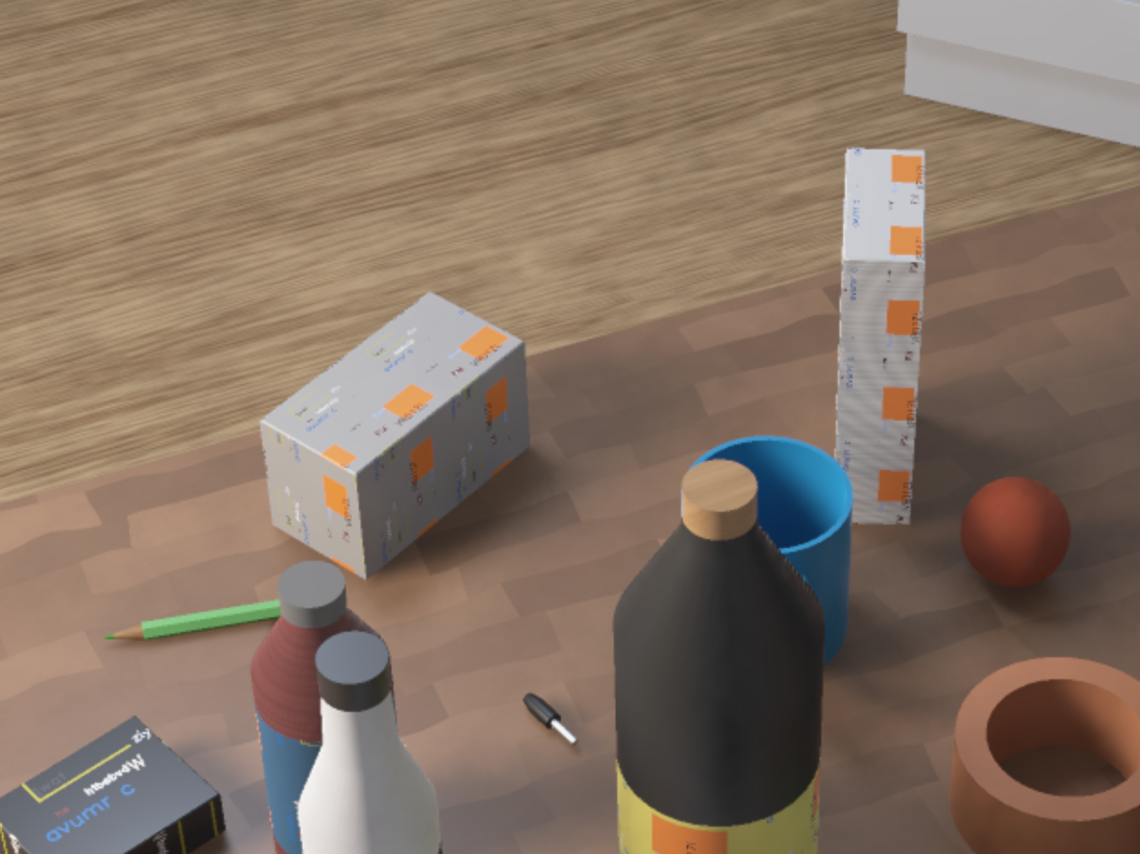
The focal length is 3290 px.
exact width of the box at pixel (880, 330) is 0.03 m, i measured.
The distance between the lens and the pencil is 1.26 m.
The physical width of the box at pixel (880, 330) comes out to 0.03 m.
